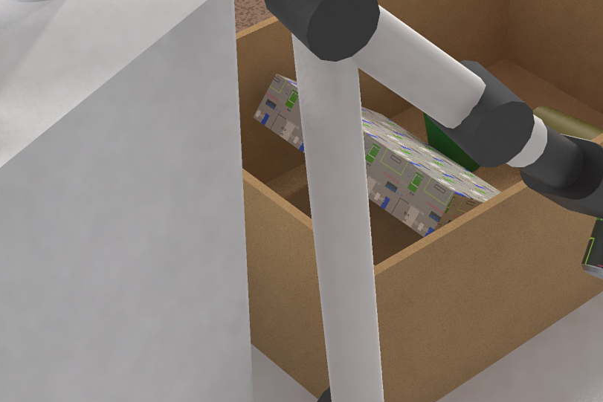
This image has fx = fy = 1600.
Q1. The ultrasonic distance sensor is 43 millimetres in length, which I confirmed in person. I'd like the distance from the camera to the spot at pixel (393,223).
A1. ~1843 millimetres

